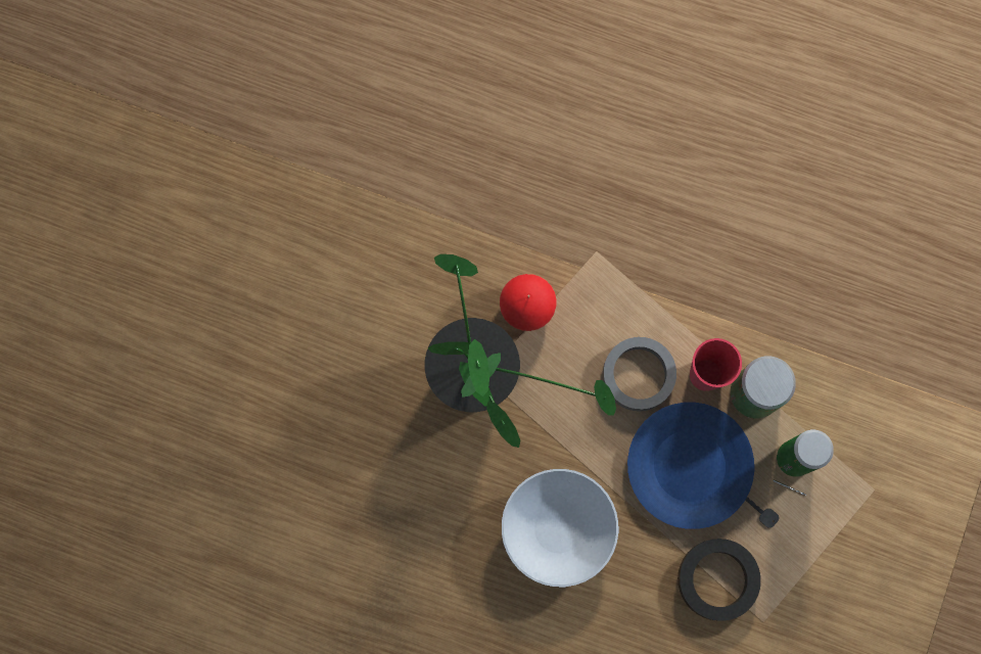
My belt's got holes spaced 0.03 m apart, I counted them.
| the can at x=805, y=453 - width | 0.05 m |
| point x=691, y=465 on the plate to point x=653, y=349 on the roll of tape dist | 0.17 m |
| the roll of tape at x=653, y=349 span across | 0.1 m |
